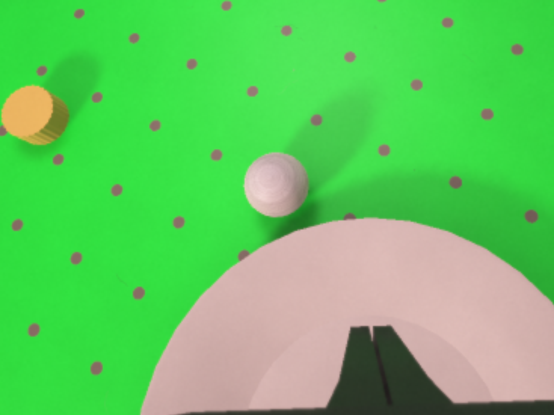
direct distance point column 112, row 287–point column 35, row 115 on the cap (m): 0.13
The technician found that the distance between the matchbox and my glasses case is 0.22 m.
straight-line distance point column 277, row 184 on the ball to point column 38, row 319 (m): 0.18
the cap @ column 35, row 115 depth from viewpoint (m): 0.42
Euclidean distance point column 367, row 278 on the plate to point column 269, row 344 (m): 0.07
